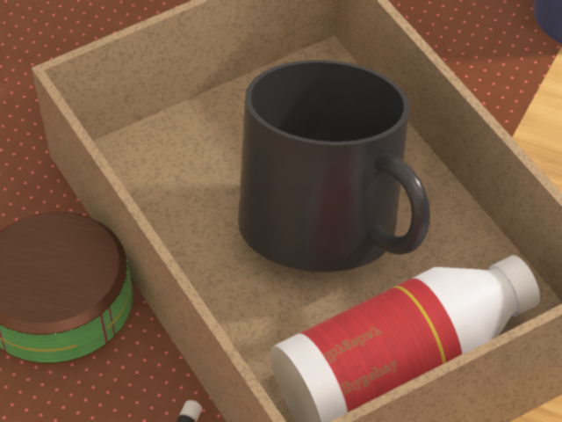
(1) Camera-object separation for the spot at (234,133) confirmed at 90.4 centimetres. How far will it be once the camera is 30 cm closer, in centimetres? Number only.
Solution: 60.4
